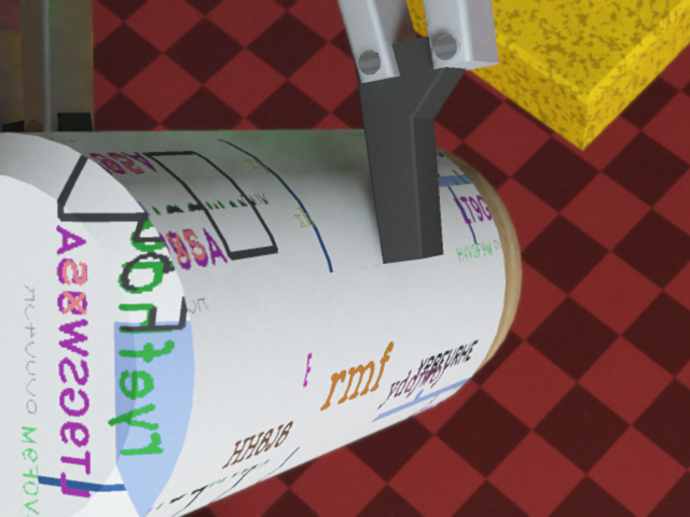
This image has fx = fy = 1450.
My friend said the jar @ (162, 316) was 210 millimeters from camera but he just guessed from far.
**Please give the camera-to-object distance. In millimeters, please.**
209 millimeters.

